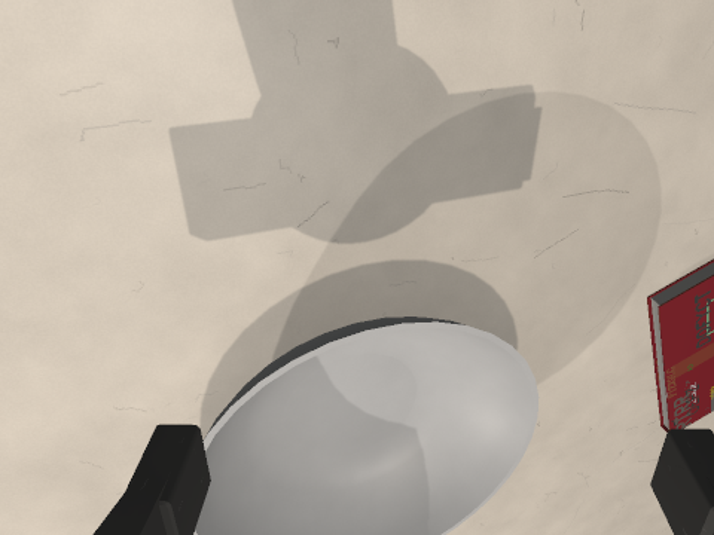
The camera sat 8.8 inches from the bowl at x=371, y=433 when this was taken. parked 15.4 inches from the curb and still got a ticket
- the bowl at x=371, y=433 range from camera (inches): 8.8
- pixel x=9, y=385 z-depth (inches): 6.6
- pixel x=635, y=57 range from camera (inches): 6.8
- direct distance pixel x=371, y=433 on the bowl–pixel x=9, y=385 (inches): 4.7
